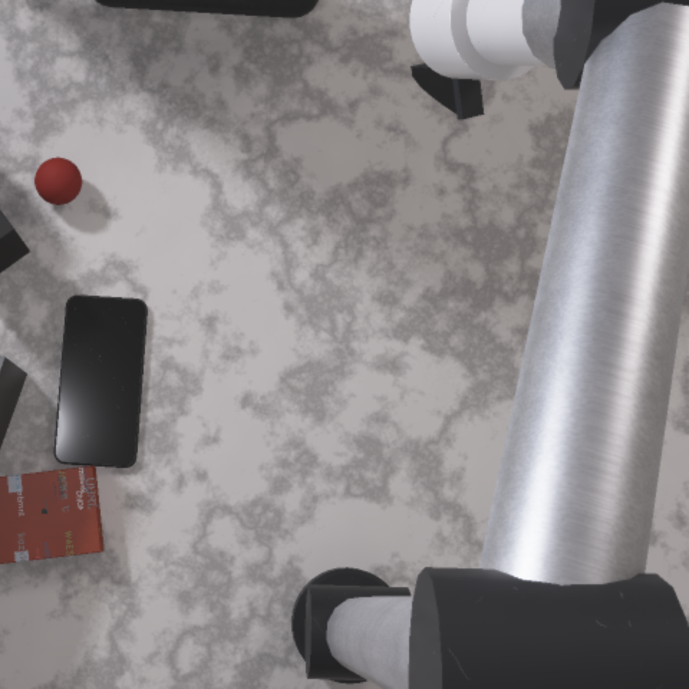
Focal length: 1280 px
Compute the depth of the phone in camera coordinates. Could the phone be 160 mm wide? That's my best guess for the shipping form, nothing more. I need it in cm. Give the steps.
True size: about 7.2 cm
Endpoints: (60, 378), (140, 384)
Apparent size = sqrt((140 - 60)^2 + (384 - 378)^2) = 80 px
Distance = focal length * true size / apparent size = 1280 * 7.2 / 80 = 115.2 cm
